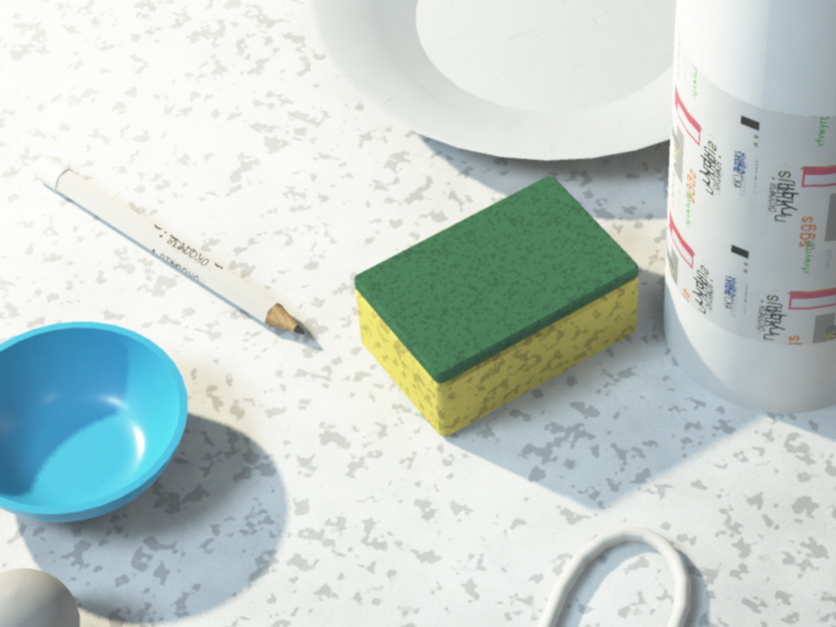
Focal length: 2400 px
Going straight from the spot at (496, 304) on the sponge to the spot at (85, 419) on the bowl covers 157 millimeters.
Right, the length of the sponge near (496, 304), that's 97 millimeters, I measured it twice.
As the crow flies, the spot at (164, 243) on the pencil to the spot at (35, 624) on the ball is 189 millimeters.
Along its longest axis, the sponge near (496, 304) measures 97 millimeters.
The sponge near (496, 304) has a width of 67 millimeters.
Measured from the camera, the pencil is 920 millimeters away.
